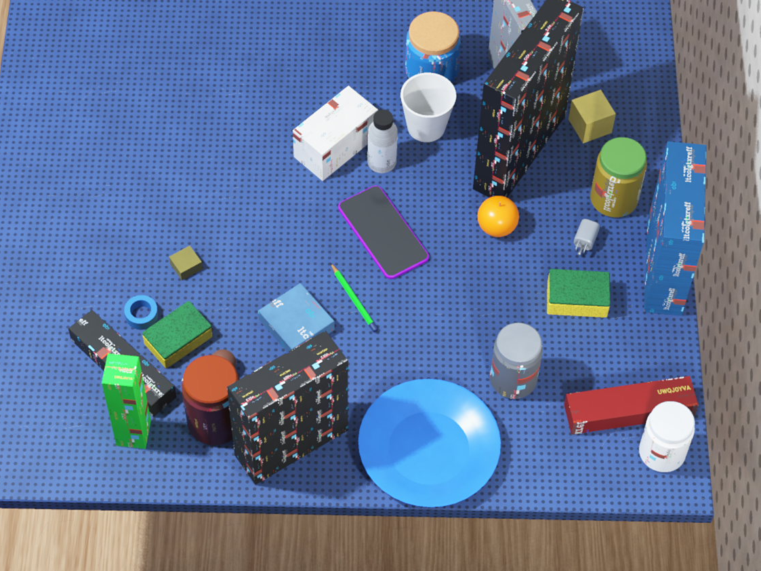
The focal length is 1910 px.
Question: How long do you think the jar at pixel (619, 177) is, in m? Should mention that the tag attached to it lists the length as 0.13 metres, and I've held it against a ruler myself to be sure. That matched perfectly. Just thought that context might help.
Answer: 0.13 metres.

